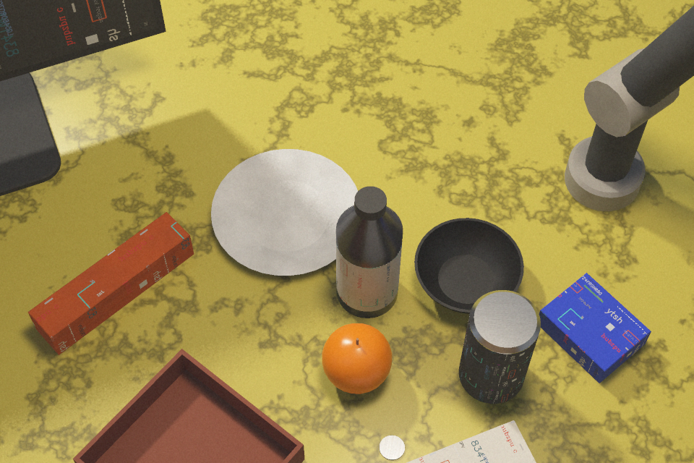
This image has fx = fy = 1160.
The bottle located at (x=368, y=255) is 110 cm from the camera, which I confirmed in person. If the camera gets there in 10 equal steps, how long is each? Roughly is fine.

11 cm.

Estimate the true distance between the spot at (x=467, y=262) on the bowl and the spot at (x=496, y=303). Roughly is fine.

About 16 cm.

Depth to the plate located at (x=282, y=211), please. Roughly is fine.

About 127 cm.

